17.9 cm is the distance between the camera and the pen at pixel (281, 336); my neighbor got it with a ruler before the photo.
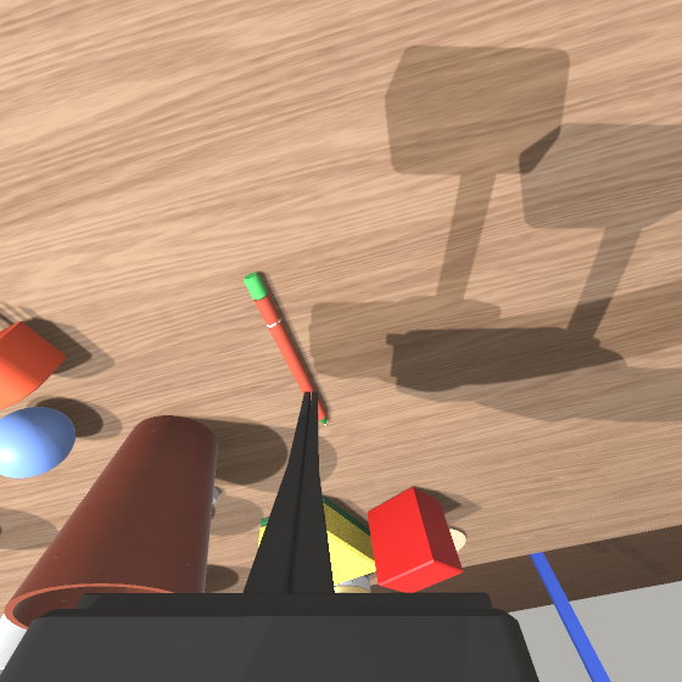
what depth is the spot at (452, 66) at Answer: Approximately 12.3 cm
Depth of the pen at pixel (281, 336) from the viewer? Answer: 17.9 cm
